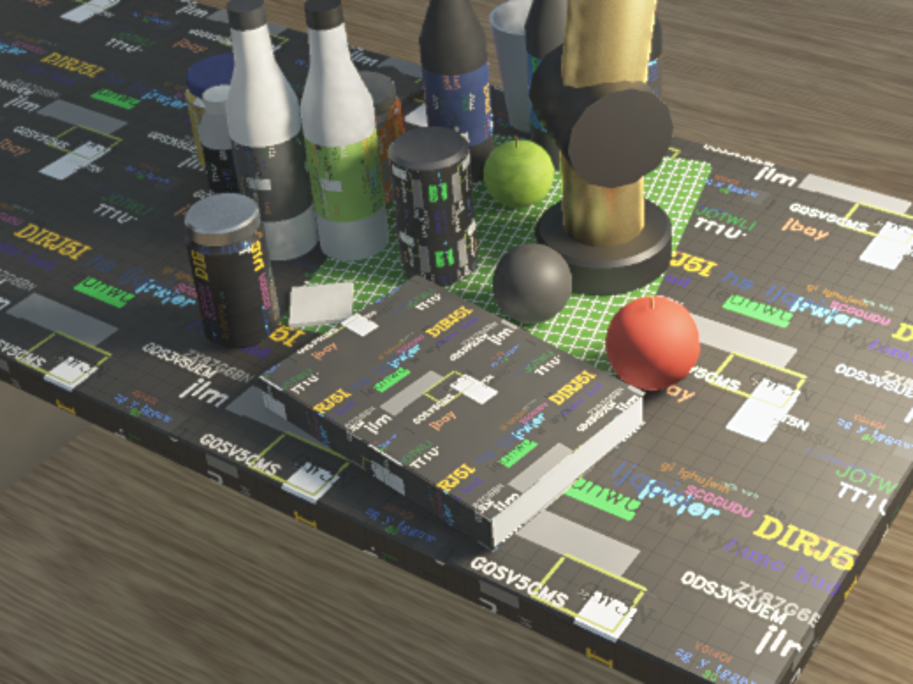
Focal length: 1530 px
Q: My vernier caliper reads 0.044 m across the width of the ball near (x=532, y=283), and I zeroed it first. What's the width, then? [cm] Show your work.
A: Real span = 4.4 cm (given)
There's nothing to calculate: the width is 4.4 cm.
